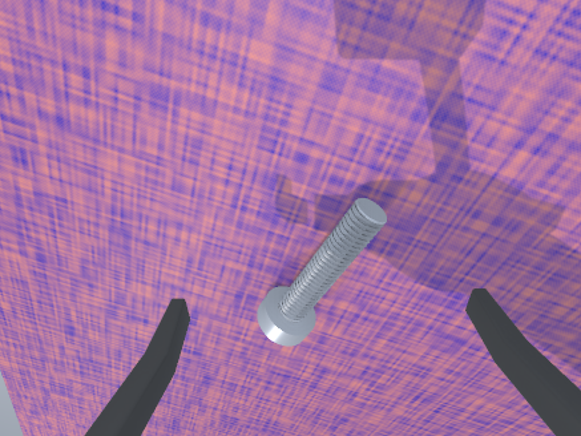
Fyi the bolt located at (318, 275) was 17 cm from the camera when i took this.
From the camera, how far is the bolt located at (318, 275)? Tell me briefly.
From what you told me, 17 cm.
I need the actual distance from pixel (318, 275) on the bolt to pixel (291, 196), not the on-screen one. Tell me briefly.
4.1 cm
